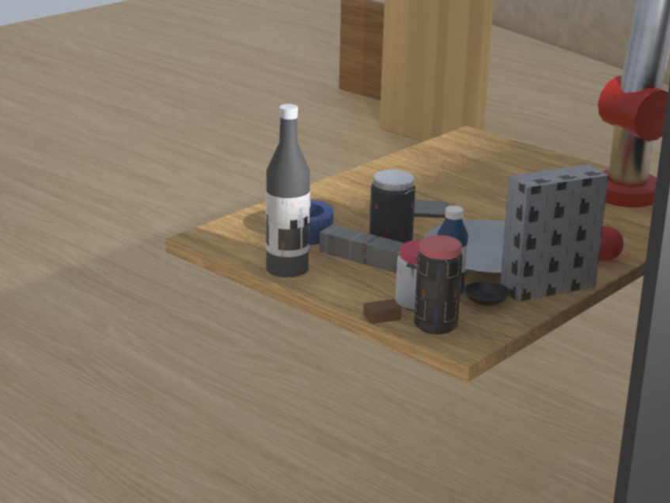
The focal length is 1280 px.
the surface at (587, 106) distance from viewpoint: 569 cm
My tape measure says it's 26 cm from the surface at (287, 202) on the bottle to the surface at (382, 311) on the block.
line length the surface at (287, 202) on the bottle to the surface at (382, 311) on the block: 26 cm
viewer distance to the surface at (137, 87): 577 cm
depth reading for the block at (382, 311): 208 cm
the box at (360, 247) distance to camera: 229 cm
